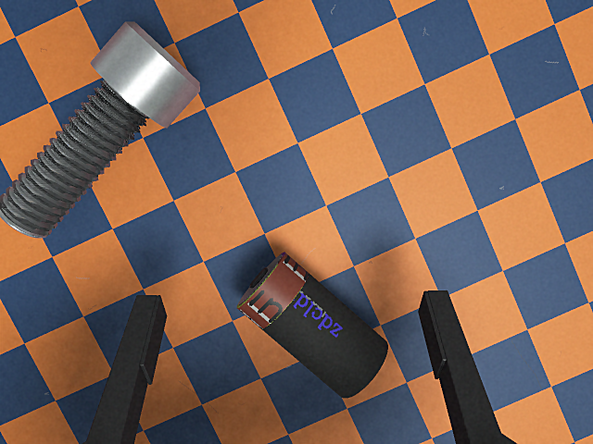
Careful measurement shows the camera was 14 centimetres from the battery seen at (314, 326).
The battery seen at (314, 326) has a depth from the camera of 14 centimetres.
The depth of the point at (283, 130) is 15.6 centimetres.
